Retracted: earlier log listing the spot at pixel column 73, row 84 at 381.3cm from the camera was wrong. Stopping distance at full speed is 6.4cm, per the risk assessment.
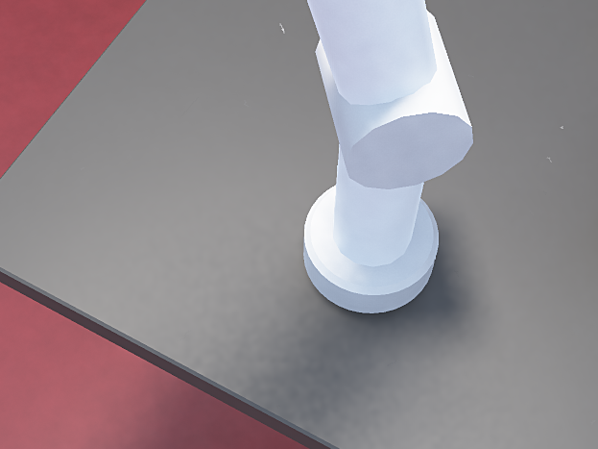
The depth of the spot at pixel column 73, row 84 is 175.6cm.
